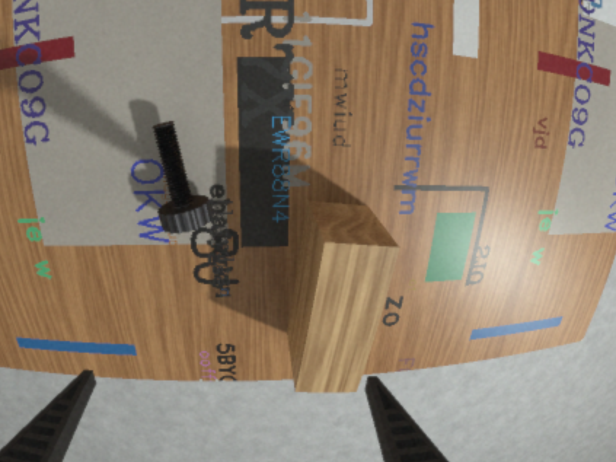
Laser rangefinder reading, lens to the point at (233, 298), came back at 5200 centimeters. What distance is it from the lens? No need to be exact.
That 5200 centimeters doesn't fit this picture. I'd estimate 21 centimeters.
